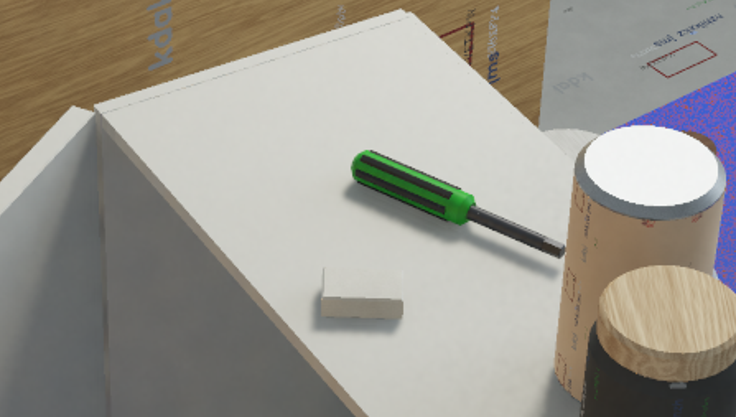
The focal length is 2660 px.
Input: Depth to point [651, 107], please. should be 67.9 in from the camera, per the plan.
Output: 128.6 in
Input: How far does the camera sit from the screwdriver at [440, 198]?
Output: 51.7 in
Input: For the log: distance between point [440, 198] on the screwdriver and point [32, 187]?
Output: 8.2 in
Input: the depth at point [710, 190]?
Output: 45.2 in
